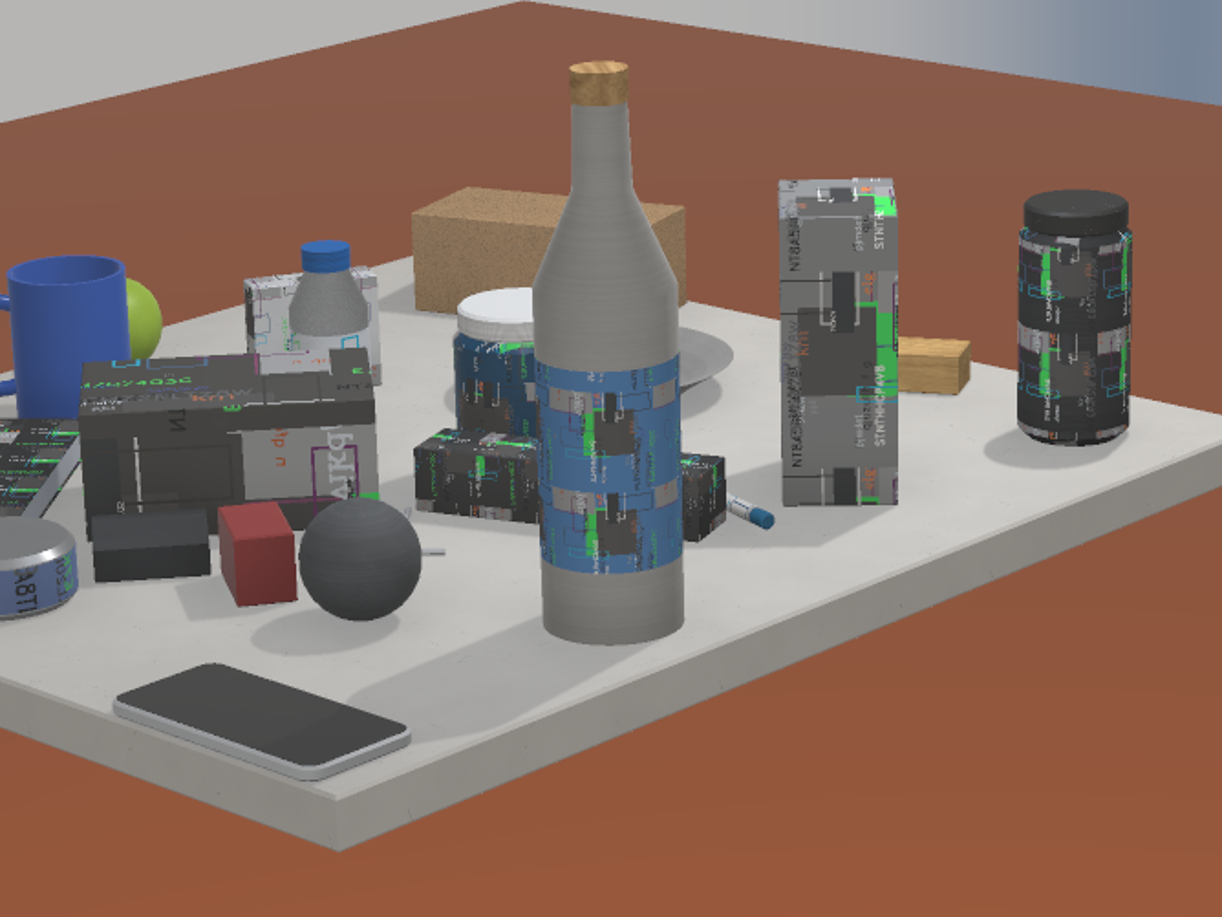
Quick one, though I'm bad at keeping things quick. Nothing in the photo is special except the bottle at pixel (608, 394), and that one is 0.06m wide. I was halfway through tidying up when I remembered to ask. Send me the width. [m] 0.06m
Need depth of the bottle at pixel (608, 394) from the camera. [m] 1.69m
